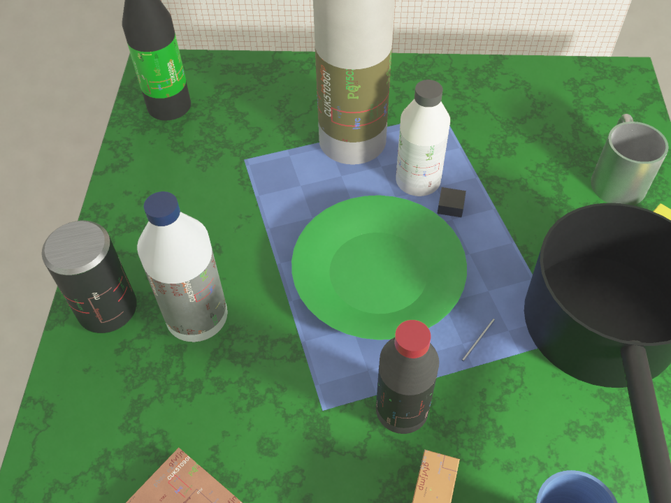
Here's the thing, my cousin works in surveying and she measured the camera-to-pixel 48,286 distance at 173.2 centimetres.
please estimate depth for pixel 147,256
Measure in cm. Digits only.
67.2
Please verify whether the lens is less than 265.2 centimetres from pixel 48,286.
Yes.
